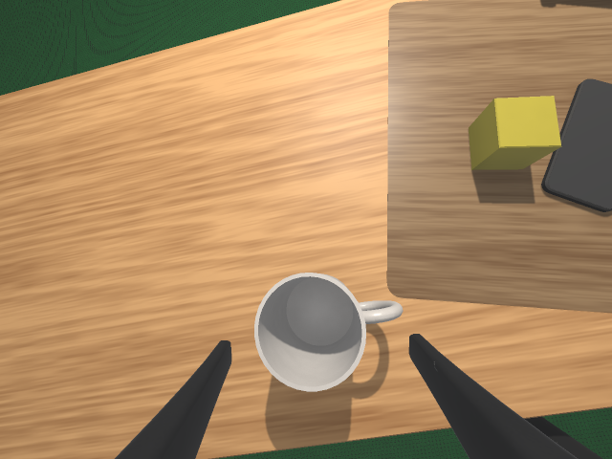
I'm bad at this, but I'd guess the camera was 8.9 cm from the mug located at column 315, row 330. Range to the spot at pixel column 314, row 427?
26.9 cm
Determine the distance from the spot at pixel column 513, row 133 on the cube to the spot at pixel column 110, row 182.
48.7 cm
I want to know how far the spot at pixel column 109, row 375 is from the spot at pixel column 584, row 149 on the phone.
60.3 cm
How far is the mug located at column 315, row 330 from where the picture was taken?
28.3 cm
